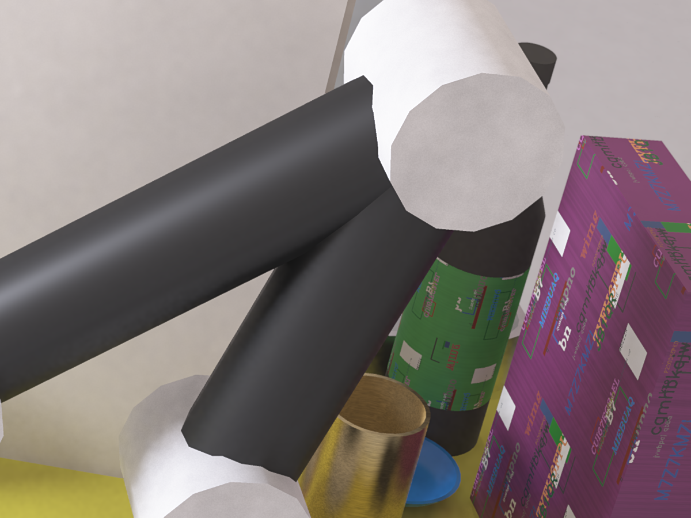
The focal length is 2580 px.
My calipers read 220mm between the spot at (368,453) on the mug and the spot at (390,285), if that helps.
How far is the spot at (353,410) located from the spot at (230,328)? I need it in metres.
0.1
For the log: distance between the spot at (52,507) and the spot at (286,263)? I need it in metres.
0.3
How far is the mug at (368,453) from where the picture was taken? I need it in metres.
1.6
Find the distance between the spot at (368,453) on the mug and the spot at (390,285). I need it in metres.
0.22
